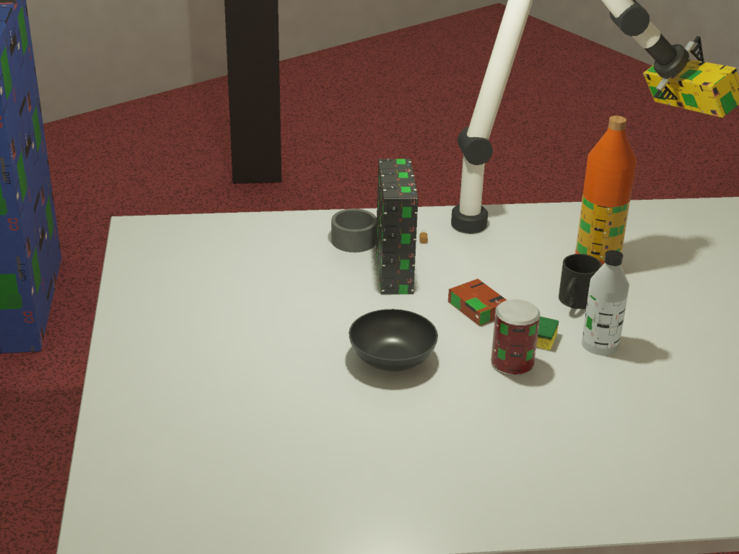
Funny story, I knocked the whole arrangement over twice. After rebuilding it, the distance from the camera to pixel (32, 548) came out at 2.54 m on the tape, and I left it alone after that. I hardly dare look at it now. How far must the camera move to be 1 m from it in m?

1.54 m.

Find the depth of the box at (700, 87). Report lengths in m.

2.25 m.

